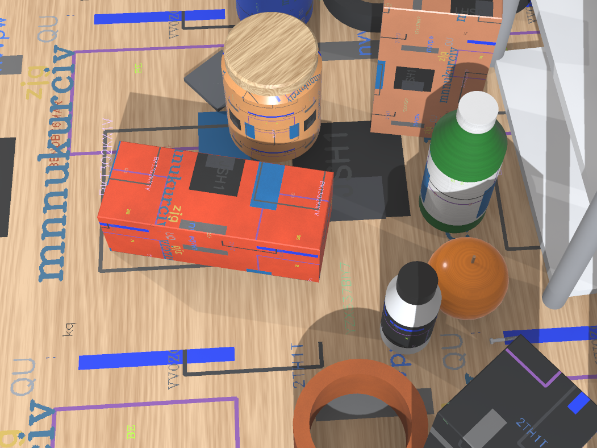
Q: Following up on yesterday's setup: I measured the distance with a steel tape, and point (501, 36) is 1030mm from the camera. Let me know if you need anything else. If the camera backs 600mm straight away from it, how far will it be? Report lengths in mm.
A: 1630
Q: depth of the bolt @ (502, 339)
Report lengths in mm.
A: 932
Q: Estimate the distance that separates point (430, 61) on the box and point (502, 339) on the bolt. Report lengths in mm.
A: 264
